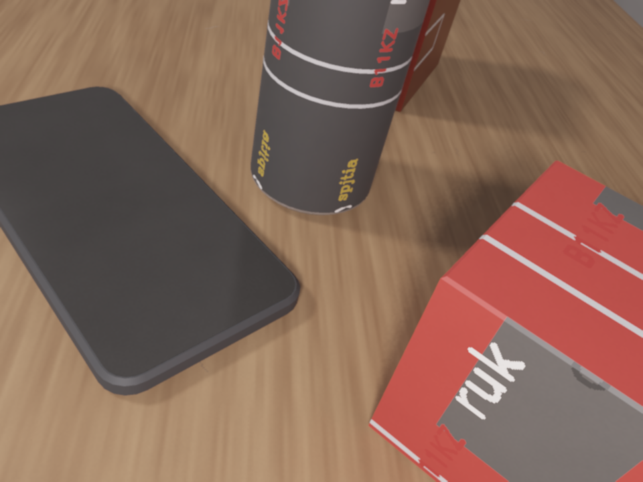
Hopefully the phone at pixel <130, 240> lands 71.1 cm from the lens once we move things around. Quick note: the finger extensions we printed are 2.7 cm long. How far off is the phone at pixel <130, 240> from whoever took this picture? around 19.4 cm
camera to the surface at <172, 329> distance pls around 17.1 cm
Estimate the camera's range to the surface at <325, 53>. around 18.2 cm
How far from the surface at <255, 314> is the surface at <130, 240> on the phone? around 5.2 cm
